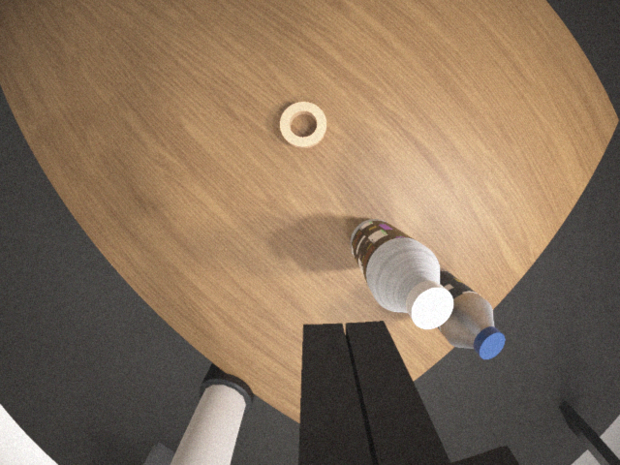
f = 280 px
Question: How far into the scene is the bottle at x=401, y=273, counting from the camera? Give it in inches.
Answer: approximately 7.7 in

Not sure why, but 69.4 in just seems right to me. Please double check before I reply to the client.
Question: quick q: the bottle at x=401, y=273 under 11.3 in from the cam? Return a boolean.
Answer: true

